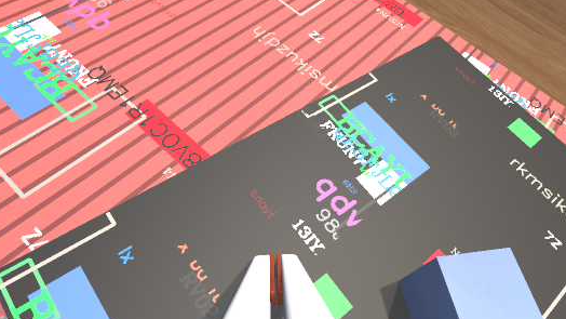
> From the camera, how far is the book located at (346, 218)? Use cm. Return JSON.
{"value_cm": 15.6}
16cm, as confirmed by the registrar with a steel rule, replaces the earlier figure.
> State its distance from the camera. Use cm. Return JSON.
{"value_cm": 16}
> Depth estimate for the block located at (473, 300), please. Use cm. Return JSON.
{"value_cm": 12.3}
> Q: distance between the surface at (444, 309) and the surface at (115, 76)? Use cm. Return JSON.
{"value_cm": 18.8}
